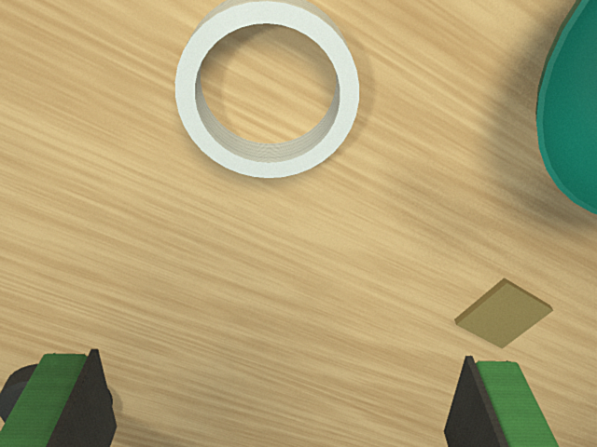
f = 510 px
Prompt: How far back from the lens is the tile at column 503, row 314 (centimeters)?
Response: approximately 39.1 centimeters

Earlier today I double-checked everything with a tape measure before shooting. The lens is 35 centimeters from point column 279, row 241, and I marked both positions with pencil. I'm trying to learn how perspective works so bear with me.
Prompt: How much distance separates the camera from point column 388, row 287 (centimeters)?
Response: approximately 37.8 centimeters

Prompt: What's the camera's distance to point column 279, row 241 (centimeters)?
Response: 35 centimeters

